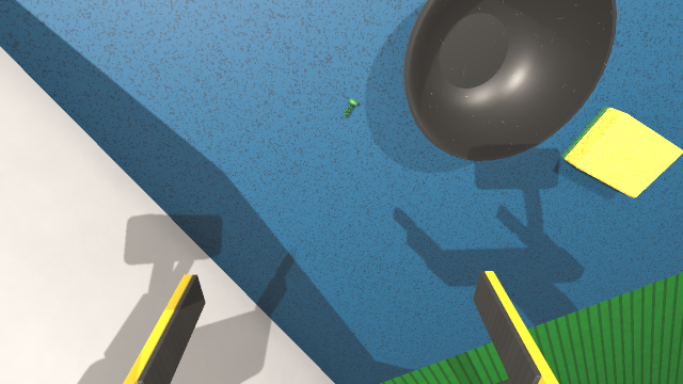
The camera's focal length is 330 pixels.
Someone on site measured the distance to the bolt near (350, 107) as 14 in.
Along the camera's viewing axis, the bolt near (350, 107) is 14 in out.
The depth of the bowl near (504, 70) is 14 in.
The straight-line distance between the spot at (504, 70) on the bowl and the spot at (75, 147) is 18 in.
